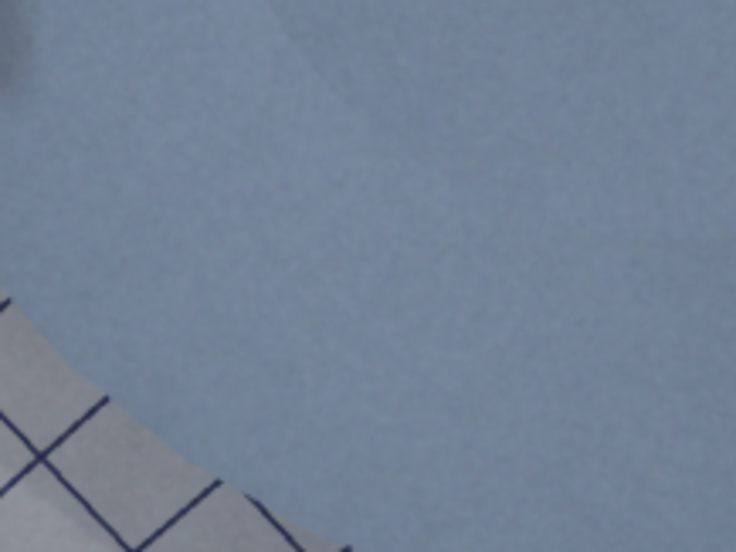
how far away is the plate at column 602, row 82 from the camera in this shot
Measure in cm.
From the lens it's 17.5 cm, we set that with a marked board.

17.5 cm

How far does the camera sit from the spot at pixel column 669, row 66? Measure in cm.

roughly 17.3 cm

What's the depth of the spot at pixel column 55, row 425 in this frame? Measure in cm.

roughly 20.3 cm

